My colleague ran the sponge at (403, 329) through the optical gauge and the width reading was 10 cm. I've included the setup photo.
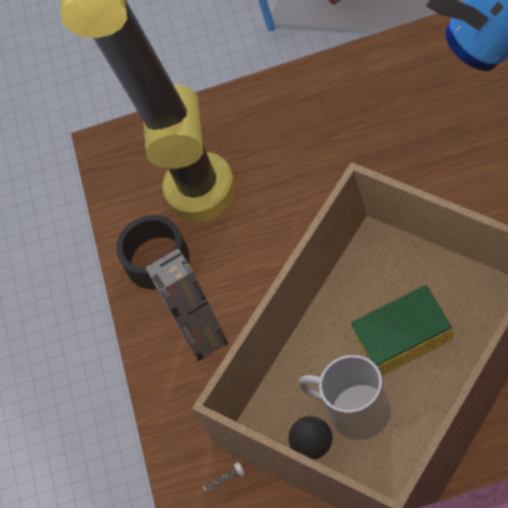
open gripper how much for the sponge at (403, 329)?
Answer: 10 cm
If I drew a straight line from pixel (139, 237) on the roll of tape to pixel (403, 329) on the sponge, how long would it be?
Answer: roughly 52 cm
